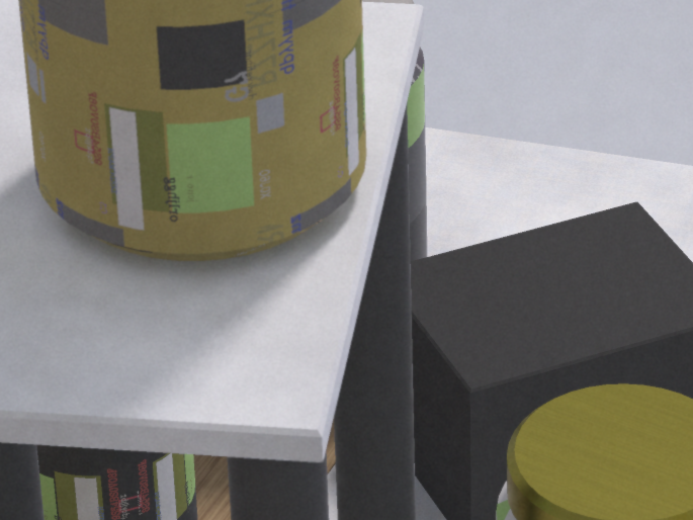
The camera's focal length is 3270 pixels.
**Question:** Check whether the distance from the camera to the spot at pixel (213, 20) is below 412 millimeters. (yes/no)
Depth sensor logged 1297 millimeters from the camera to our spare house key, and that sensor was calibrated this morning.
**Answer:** No.

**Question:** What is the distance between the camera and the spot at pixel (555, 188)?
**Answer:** ~1178 millimeters.

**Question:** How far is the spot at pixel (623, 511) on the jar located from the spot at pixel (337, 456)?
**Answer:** ~73 millimeters.

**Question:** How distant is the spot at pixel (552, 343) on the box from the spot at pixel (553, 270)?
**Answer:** ~39 millimeters.

